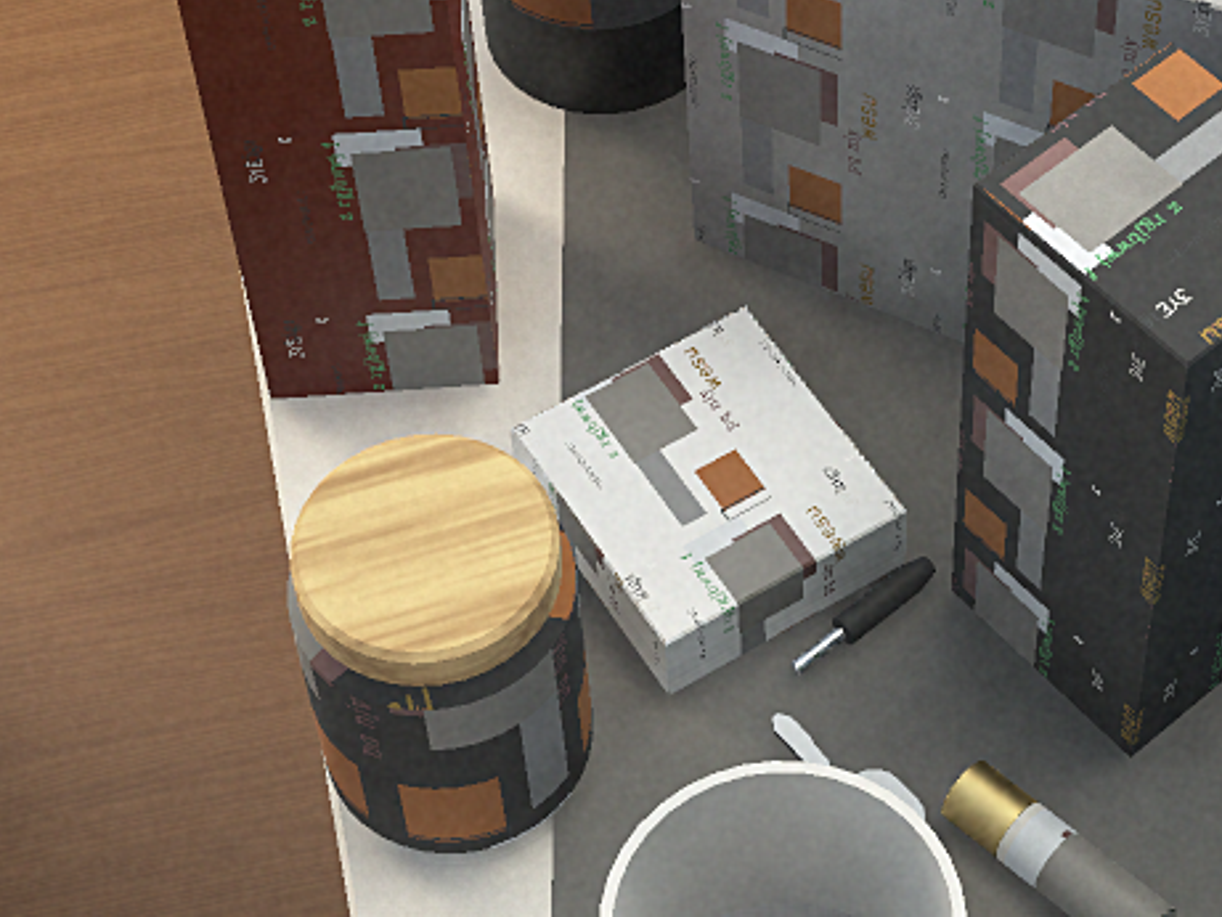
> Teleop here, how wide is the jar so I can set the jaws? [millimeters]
70
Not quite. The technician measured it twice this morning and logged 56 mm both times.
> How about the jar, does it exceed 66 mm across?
No
